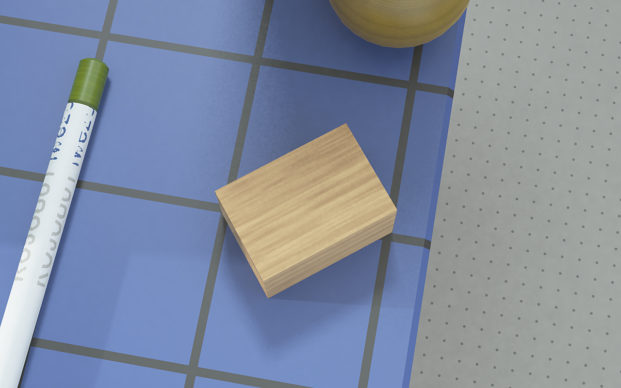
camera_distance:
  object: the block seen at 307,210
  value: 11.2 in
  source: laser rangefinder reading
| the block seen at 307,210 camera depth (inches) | 11.2 |
